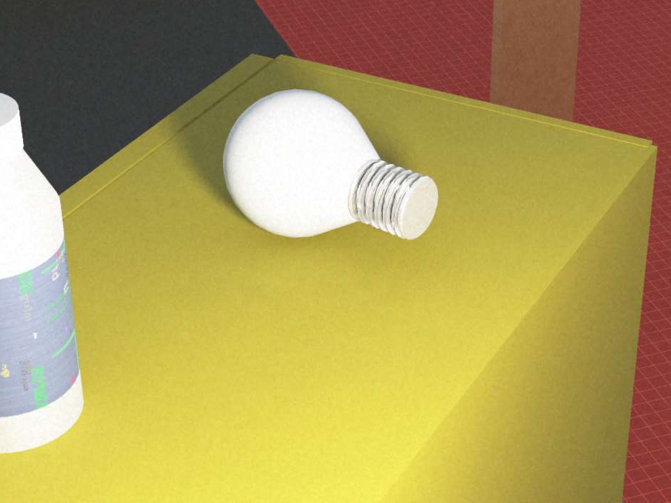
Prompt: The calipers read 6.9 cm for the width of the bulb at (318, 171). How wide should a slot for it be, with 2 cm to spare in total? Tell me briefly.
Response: It works out to 8.9 cm.

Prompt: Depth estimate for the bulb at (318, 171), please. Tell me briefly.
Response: The distance from the camera to the bulb at (318, 171) is 63.4 cm.

